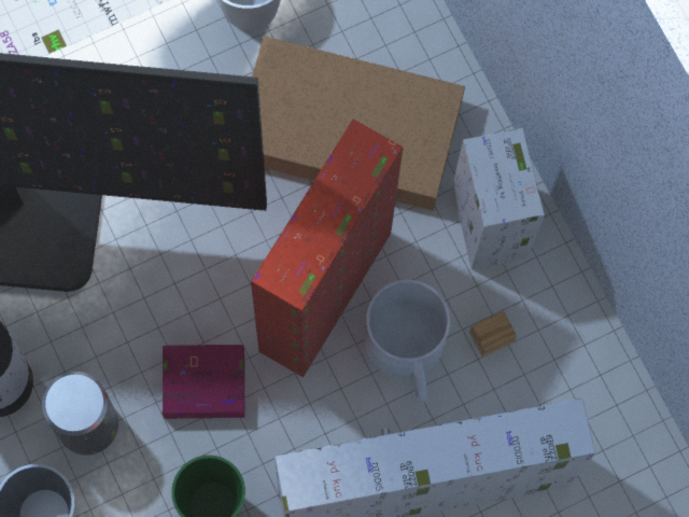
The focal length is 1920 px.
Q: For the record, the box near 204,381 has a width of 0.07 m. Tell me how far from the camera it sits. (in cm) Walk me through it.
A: Actual span ~ 7.0 cm (given)
Opposite edges: (163, 381), (243, 381)
Span in pixels = 243 - 163 = 80 px
Depth = focal length * actual span / span in pixels = 1920 * 7.0 / 80 = 168.0 cm
